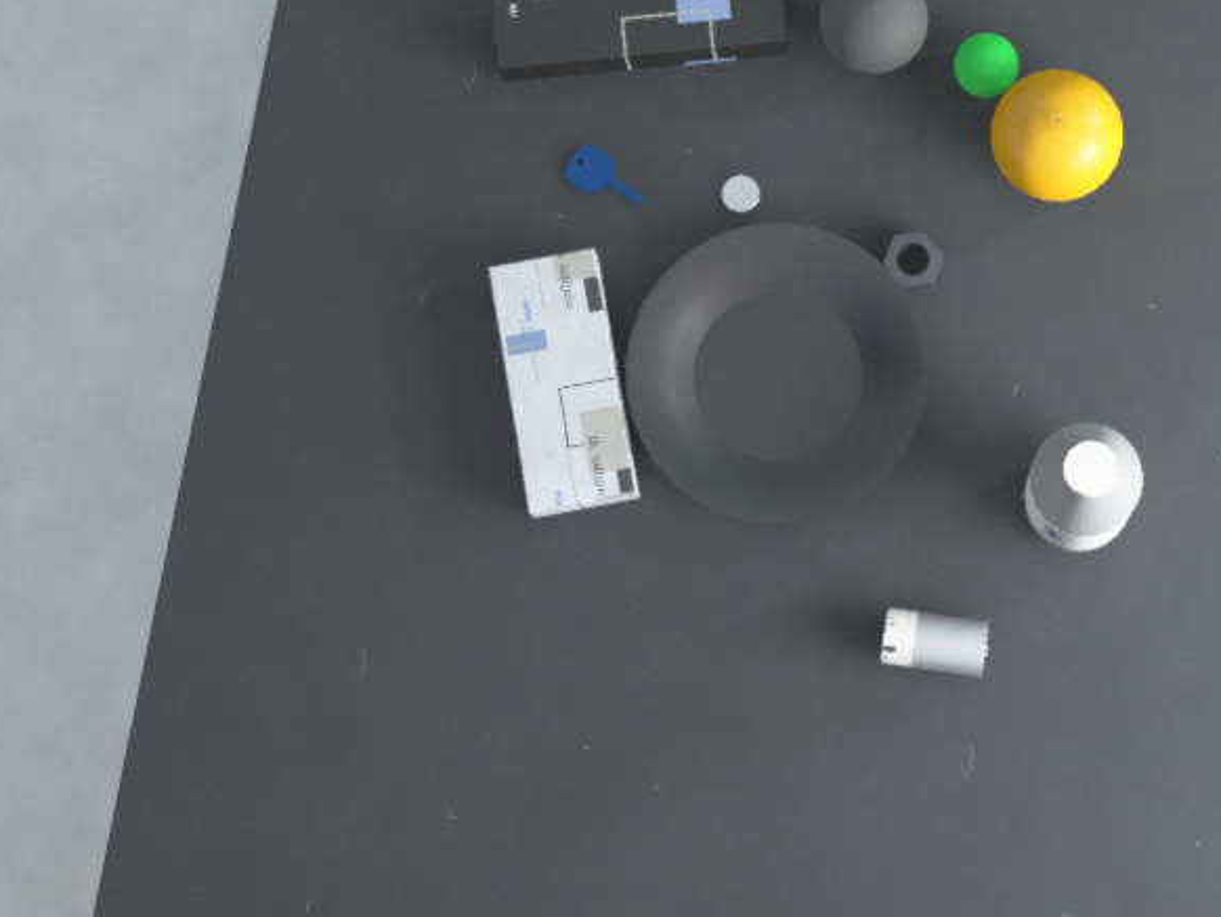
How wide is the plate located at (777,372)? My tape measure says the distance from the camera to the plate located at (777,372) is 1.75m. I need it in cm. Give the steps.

Distance from the camera: about 175.0 cm (as stated)
Edges: (626, 372), (926, 372)
Span in the image = 926 - 626 = 300 px
Focal length: about 3270 px
Real span = distance from the camera * span in the image / focal length = 175.0 * 300 / 3270 = 16.1 cm
